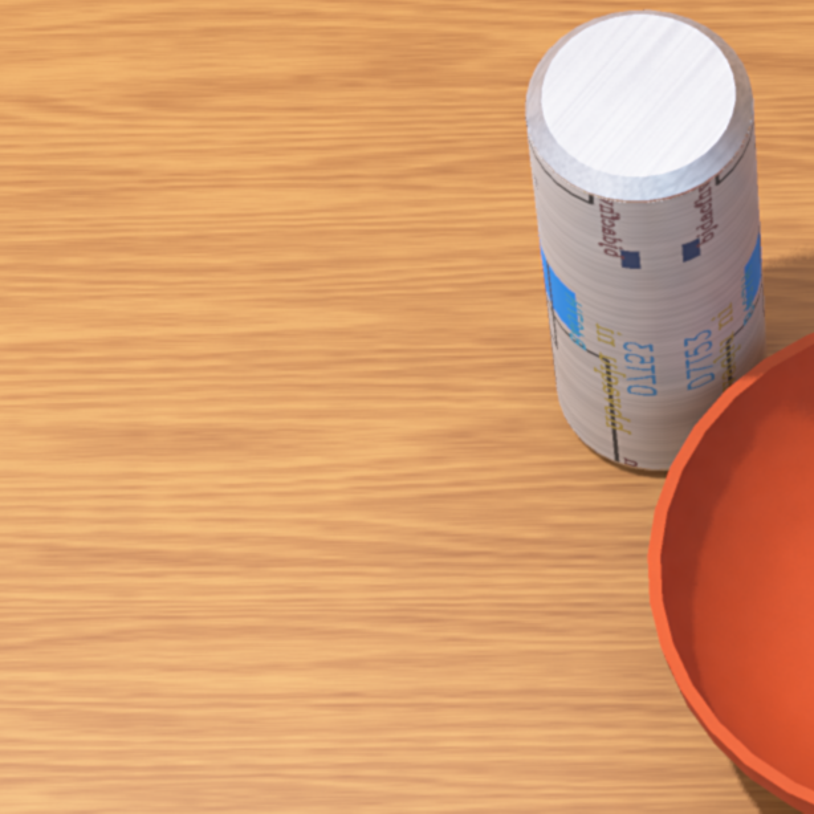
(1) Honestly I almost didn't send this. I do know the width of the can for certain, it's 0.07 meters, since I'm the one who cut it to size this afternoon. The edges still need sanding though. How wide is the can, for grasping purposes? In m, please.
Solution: 0.07 meters
